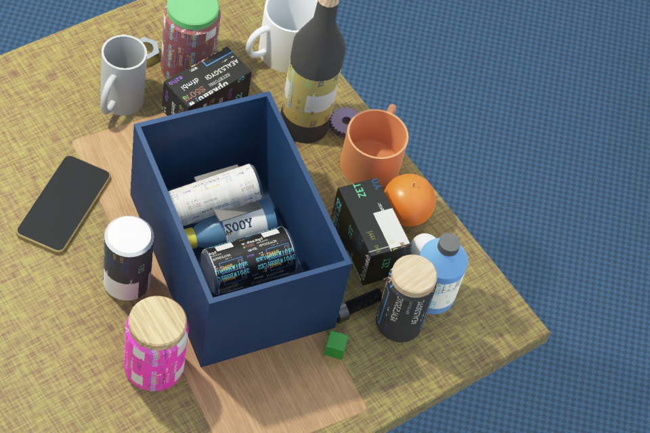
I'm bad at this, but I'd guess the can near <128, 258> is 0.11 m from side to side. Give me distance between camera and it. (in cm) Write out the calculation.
Real span ≈ 6.4 cm
Edge pixels: (104, 257), (152, 259)
Span in the image = √((152 - 104)² + (259 - 257)²) = 48 px
Focal length ≈ 1610 px
Depth = focal length × real span / span in the image = 1610 × 6.4 / 48 = 214.7 cm
